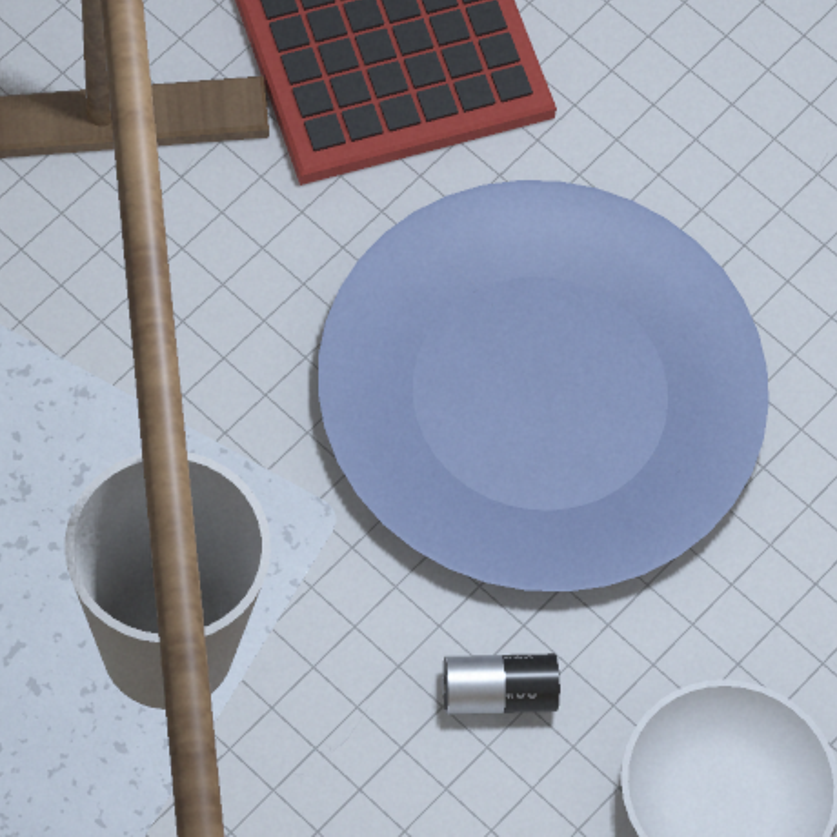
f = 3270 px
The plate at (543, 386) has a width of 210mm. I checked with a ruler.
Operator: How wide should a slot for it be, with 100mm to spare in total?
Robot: It works out to 310mm.
